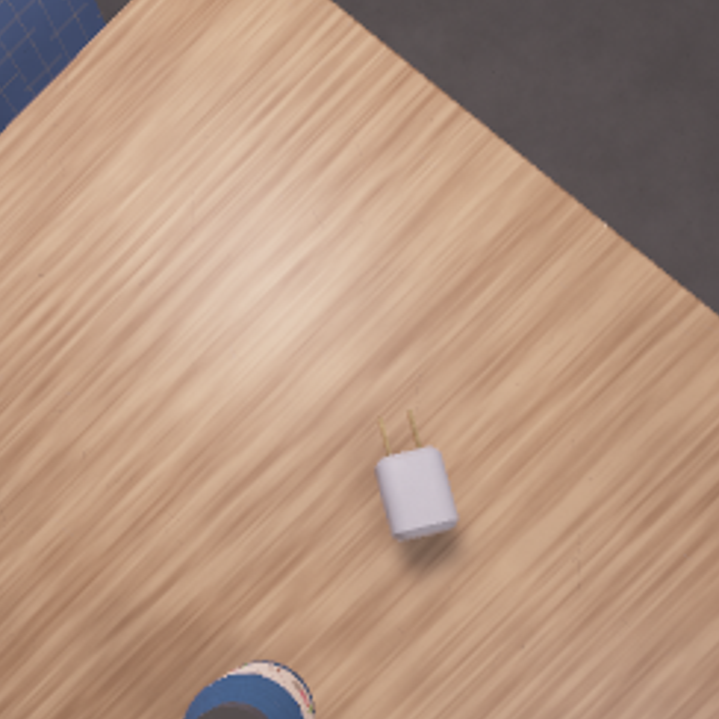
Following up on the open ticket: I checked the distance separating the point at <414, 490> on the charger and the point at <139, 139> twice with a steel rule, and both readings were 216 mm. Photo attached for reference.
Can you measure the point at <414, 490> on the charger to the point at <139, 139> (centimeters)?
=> 21.6
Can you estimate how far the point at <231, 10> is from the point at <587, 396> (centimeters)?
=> 24.9
